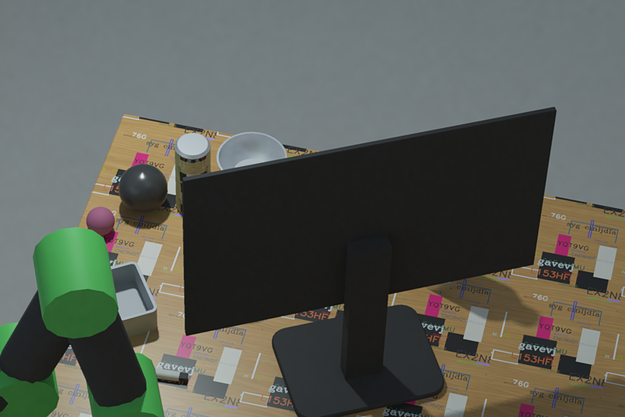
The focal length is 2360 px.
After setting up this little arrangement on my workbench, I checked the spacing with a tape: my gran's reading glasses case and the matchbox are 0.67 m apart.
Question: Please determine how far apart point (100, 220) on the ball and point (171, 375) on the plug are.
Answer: about 0.29 m

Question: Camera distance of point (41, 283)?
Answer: about 2.93 m

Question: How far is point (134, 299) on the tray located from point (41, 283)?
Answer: about 0.53 m

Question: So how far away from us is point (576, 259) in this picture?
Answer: about 3.53 m

